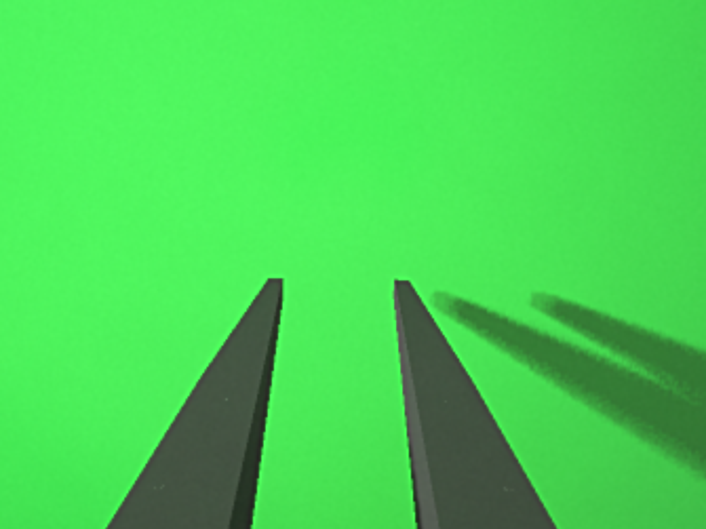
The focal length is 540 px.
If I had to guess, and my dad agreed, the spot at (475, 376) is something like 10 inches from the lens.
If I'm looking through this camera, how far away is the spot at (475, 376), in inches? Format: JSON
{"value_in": 8.2}
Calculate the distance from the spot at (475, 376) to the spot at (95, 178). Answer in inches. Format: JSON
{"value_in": 5.9}
